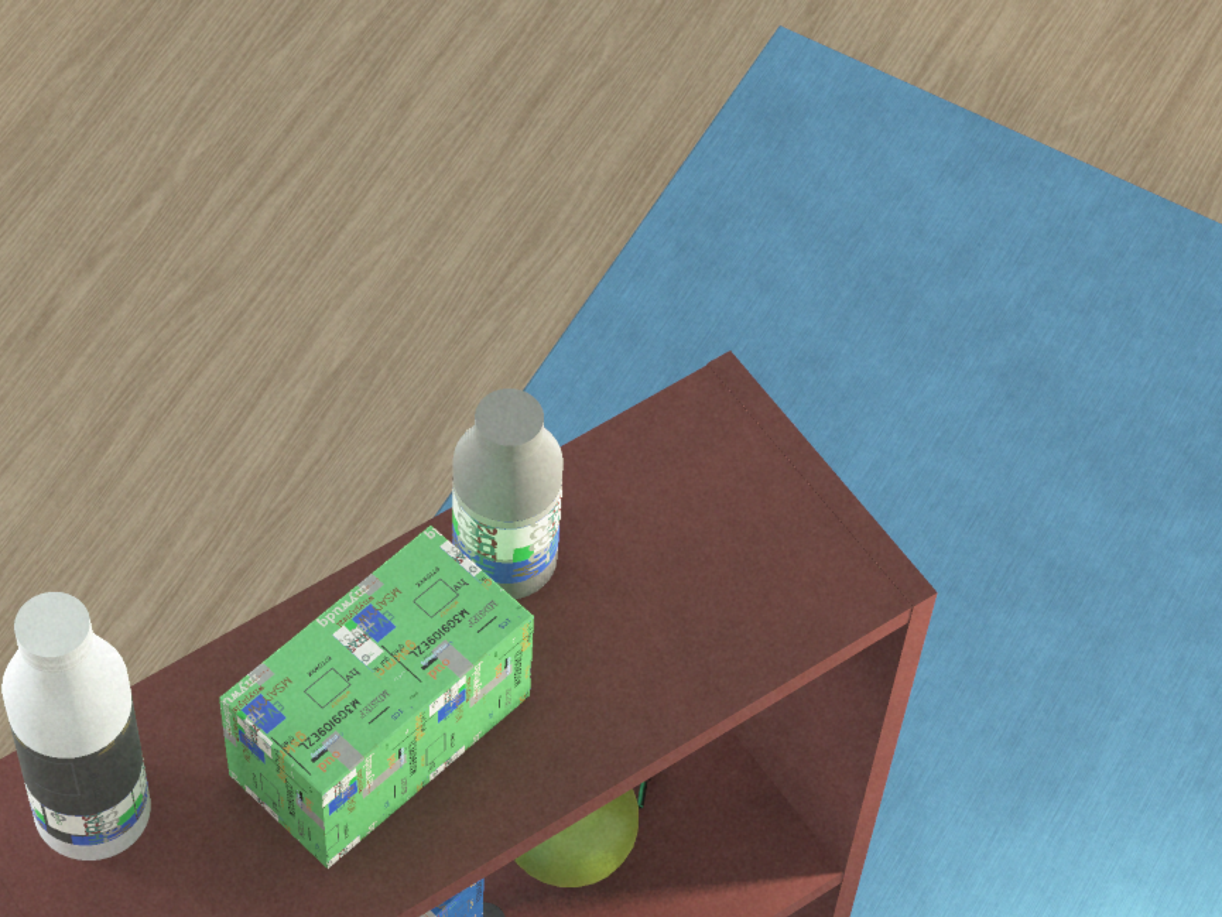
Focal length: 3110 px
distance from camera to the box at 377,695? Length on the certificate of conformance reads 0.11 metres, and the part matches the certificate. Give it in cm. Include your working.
Real size = 11.0 cm (as stated)
Edges: (255, 798), (501, 588)
Size in pixels = sqrt((501 - 255)^2 + (798 - 588)^2) = 323 px
Depth = focal length * real size / size in pixels = 3110 * 11.0 / 323 = 105.9 cm
